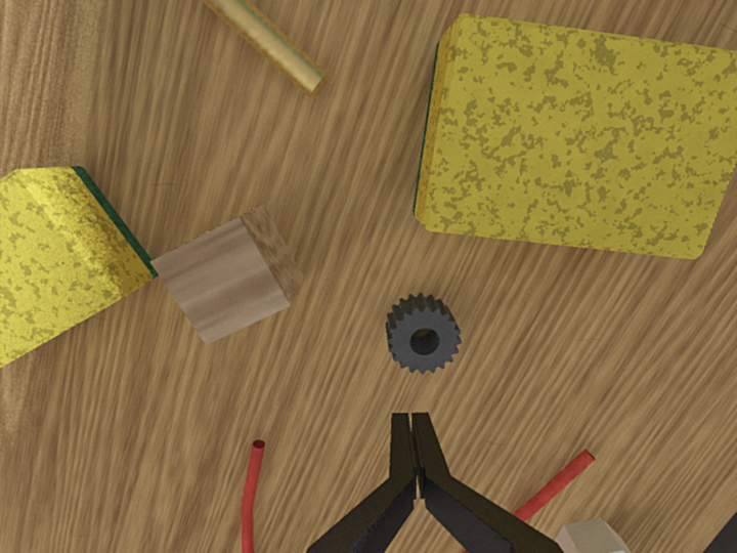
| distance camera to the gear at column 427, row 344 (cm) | 19 |
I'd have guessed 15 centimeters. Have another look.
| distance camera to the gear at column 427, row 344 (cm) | 19 |
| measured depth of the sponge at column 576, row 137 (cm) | 14 |
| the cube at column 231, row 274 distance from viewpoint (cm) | 15 |
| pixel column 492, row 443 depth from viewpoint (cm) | 22 |
